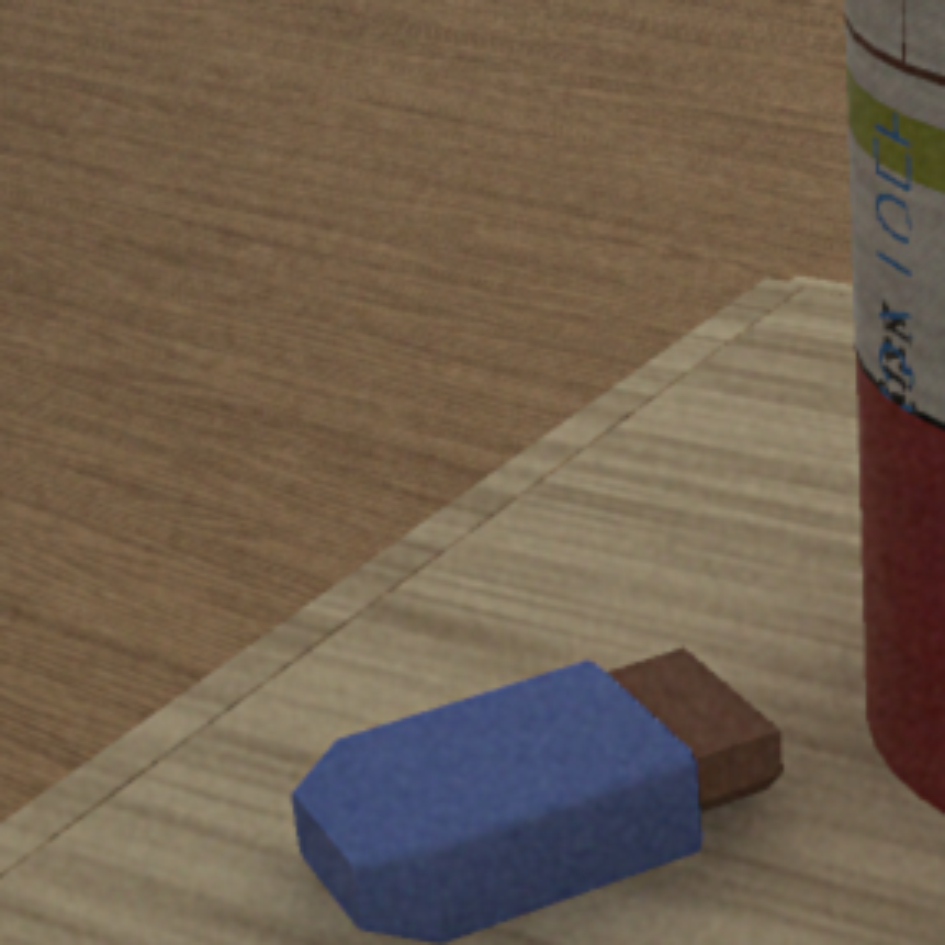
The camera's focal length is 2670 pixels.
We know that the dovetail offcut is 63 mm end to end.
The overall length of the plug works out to 44 mm.
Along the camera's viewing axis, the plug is 236 mm out.
